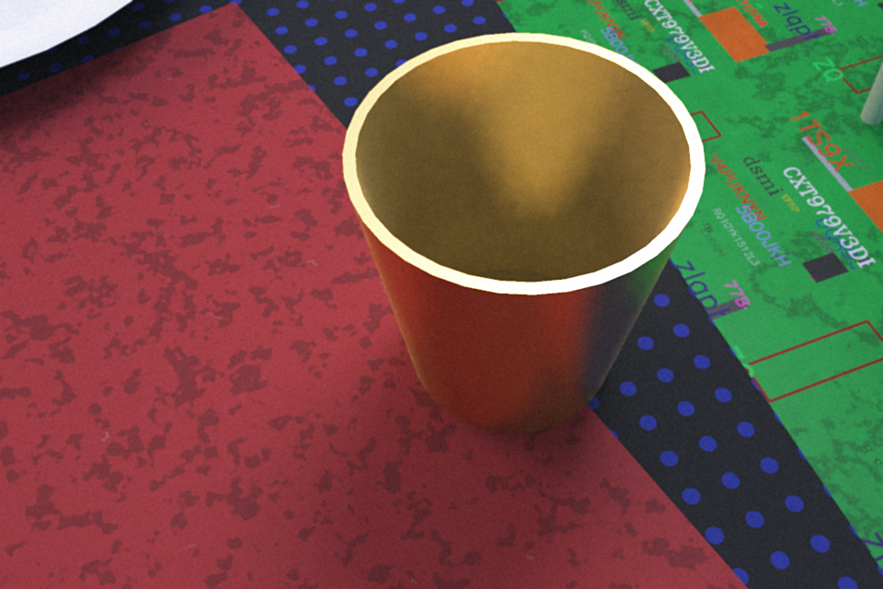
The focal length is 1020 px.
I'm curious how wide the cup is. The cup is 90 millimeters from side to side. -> 90 millimeters
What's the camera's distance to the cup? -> Depth: 334 millimeters.
